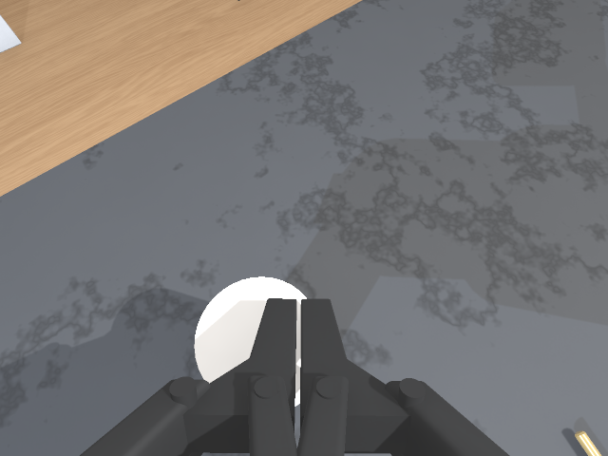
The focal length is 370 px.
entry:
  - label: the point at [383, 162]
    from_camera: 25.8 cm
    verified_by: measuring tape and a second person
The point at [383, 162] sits 25.8 cm from the camera.
